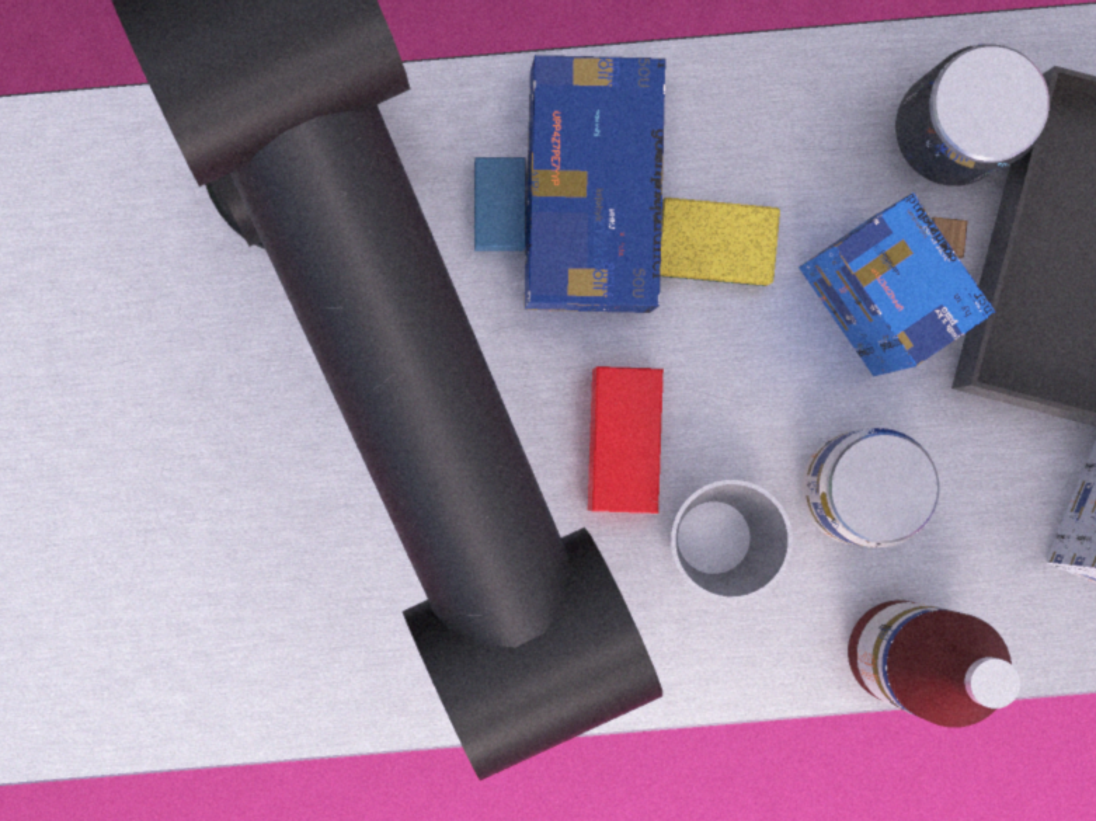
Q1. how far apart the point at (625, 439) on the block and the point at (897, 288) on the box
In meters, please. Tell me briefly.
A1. Roughly 0.23m.

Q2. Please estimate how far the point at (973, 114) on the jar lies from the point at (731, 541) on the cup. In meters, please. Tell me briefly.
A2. My estimate is 0.35m.

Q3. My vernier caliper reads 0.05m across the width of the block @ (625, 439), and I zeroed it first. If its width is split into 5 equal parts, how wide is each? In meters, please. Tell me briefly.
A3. It works out to 0.01m.

